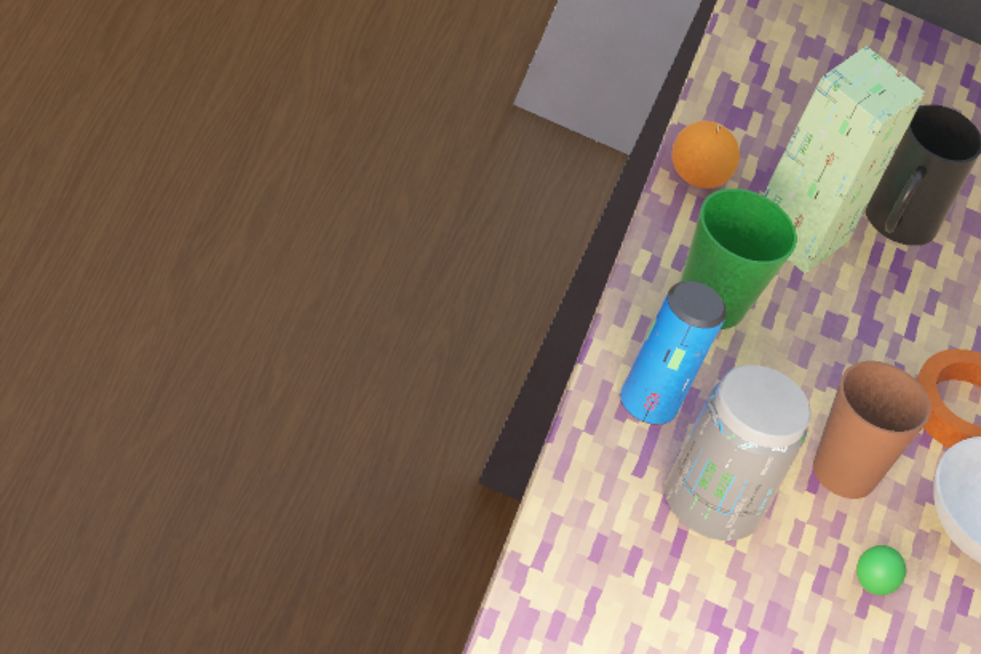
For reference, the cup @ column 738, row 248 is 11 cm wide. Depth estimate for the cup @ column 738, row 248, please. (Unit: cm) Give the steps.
Physical size ≈ 11.0 cm (as stated)
Edges: (696, 226), (769, 281)
Apparent size = √((769 - 696)² + (281 - 226)²) = 91 px
Focal length ≈ 4760 px
Depth = focal length × physical size / apparent size = 4760 × 11.0 / 91 = 575.4 cm
